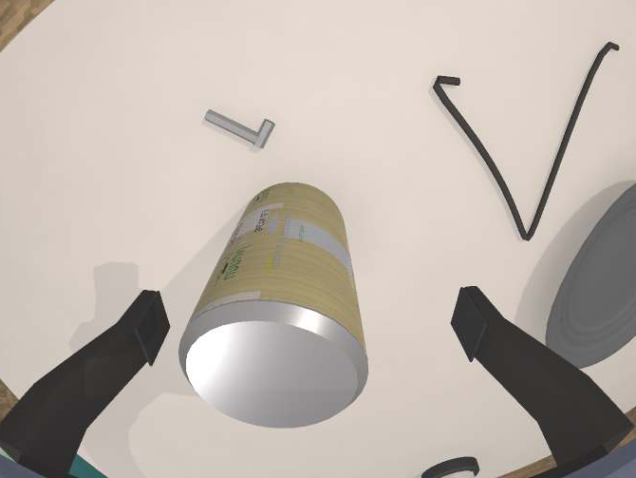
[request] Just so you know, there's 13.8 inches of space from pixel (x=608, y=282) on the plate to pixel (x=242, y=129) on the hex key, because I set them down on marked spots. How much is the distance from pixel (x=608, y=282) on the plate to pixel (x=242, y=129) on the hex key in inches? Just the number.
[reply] 13.8
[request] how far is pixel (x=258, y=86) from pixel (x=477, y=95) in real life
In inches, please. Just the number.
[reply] 5.1
